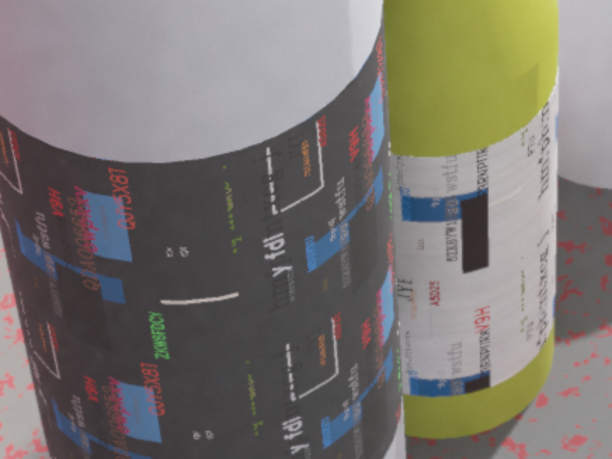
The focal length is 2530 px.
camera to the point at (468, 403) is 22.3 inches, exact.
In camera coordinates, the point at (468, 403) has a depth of 22.3 inches.
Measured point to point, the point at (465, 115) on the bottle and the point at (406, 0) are 1.1 inches apart.
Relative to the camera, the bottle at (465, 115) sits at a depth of 19.7 inches.
